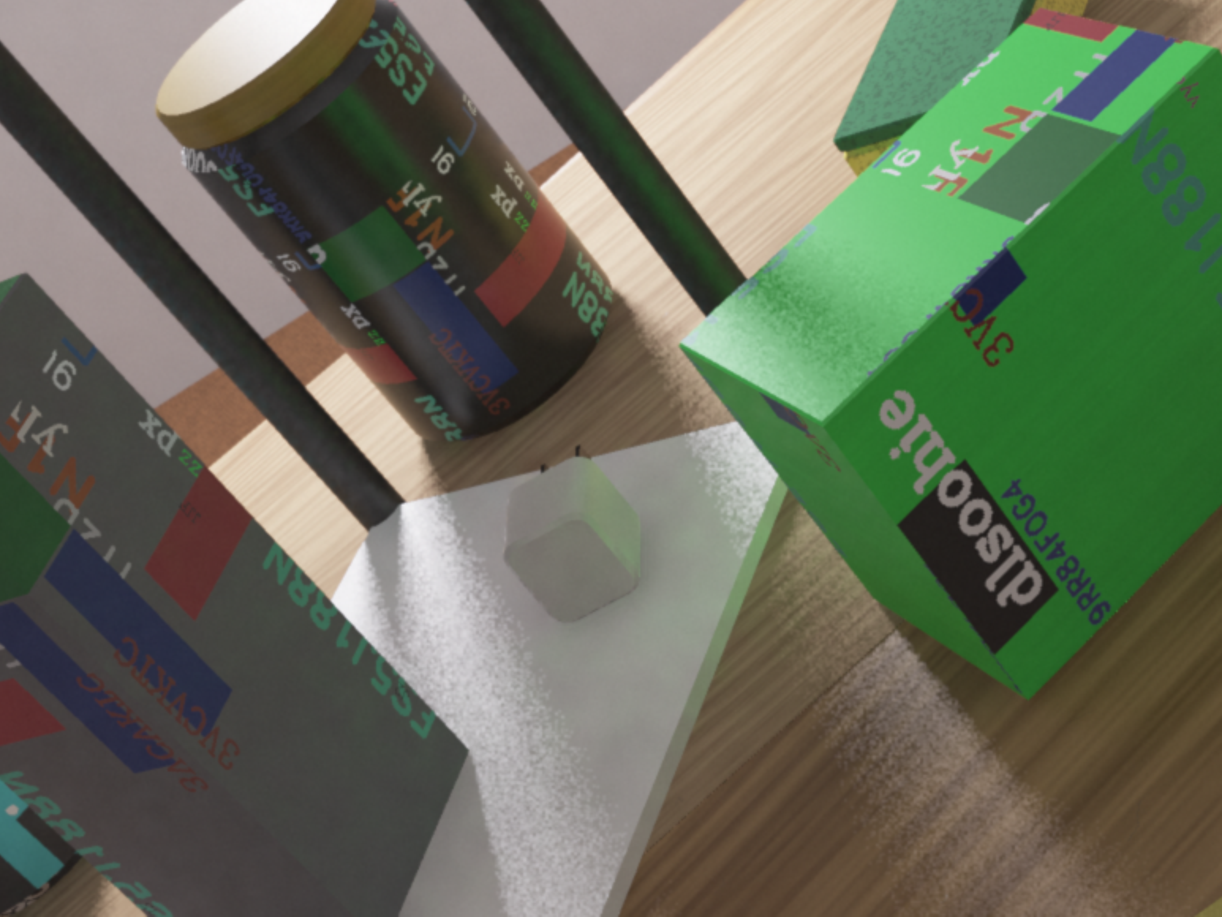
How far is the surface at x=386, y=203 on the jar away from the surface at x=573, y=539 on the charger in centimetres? 15.1
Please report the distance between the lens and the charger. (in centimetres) 72
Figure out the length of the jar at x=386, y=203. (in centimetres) 16.6
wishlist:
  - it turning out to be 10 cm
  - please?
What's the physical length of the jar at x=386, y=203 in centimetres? 16.6
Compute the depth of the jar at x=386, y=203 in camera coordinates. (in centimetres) 81.2
